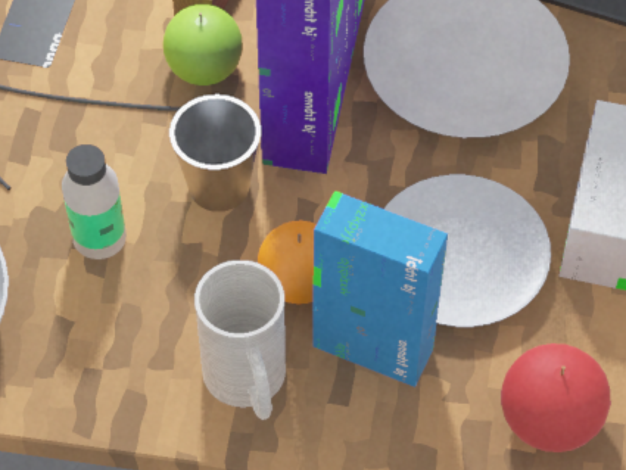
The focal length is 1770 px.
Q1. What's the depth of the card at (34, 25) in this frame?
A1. approx. 5.2 ft

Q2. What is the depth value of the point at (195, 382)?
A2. approx. 4.5 ft

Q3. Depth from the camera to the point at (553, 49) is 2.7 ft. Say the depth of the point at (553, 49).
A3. 2.7 ft

